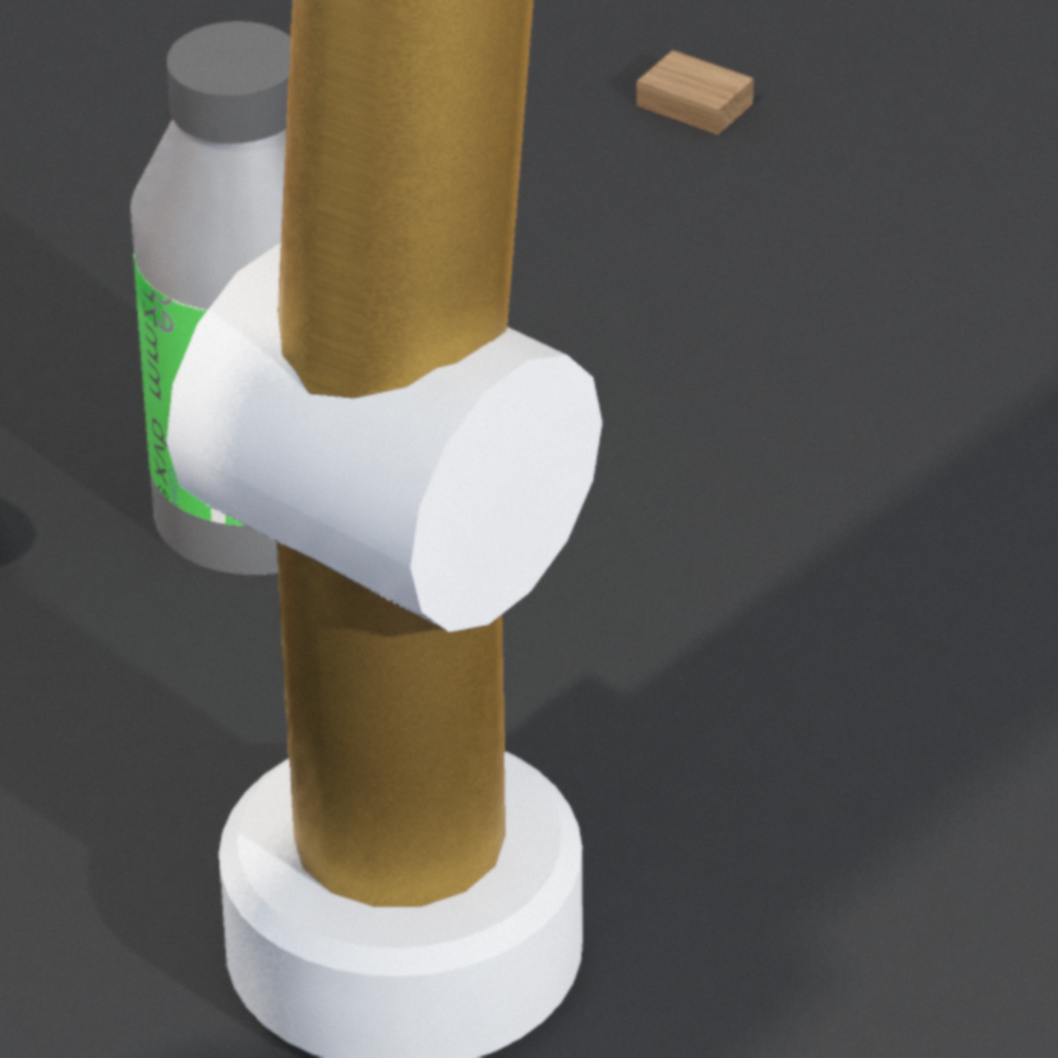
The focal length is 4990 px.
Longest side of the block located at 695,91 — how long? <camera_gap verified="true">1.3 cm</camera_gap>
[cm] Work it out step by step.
1.3 cm can't be right, so I'll go by the picture.
Depth ≈ 131.8 cm
Edges: (644, 75), (743, 109)
Size in pixels = √((743 − 644)² + (109 − 75)²) = 105 px
Real size = depth × size in pixels / focal length = 131.8 × 105 / 4990 = 2.8 cm
